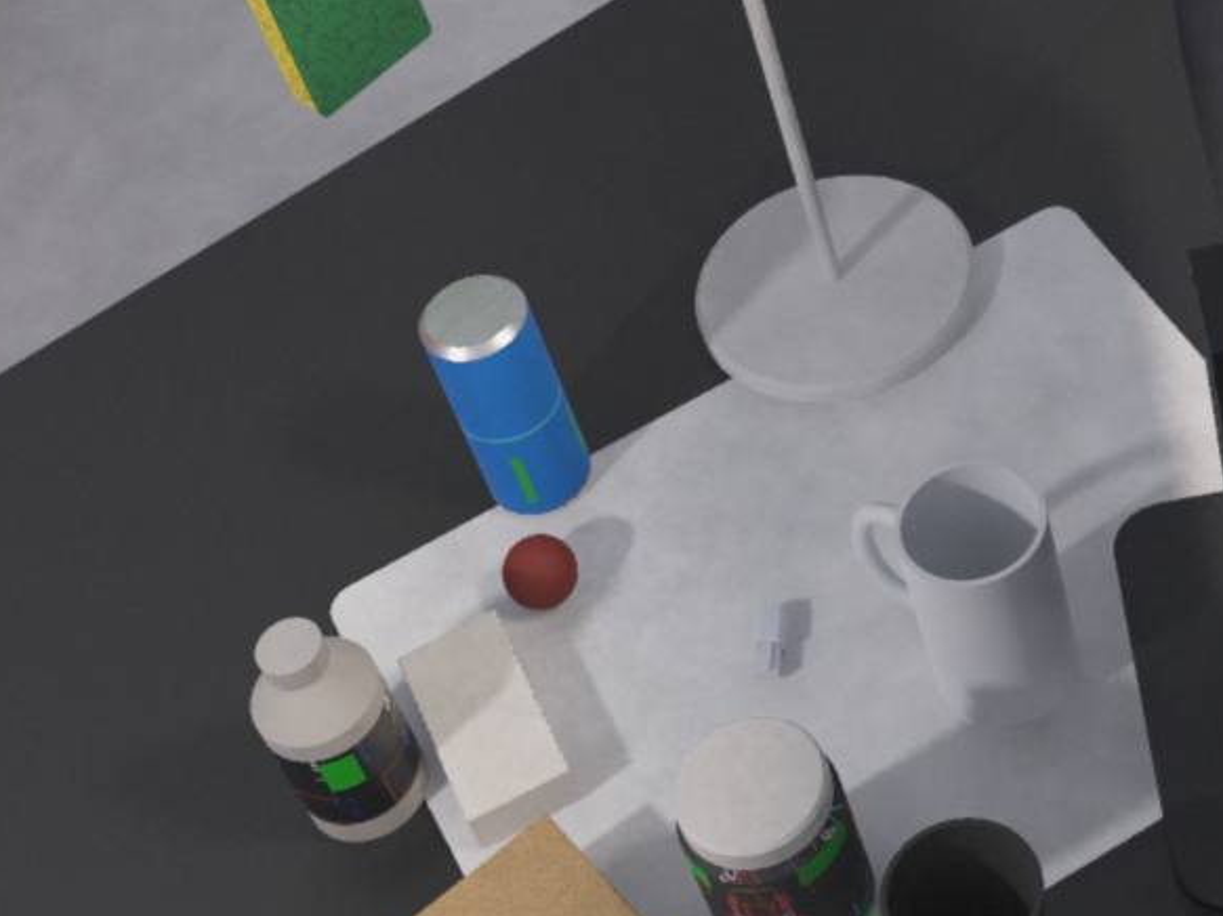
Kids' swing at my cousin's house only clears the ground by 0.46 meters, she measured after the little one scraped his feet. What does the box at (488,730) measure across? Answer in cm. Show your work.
Depth ≈ 136.1 cm
Opposite edges: (437, 753), (538, 706)
Size in the image = √((538 − 437)² + (753 − 706)²) = 111 px
Focal length ≈ 2910 px
Actual size = depth × size in the image ÷ focal length = 136.1 × 111 ÷ 2910 = 5.2 cm
